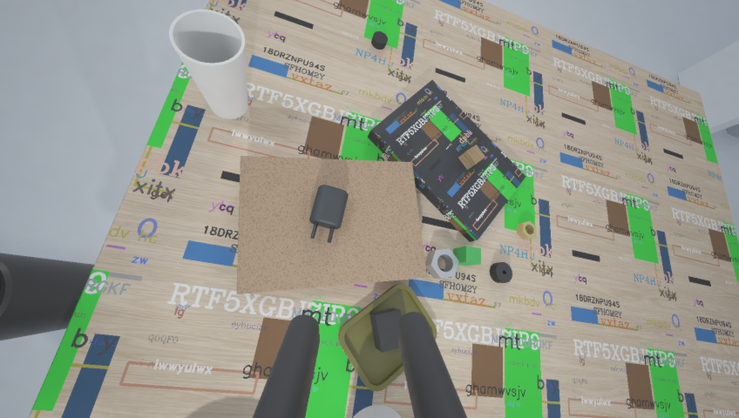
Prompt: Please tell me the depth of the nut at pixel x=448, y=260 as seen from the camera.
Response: About 16.1 inches.

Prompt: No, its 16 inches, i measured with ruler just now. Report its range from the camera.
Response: Using the given value, 16 inches.

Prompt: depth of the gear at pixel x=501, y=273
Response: Depth: 16.5 inches.

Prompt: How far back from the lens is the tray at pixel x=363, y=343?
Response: The depth is 13.9 inches.

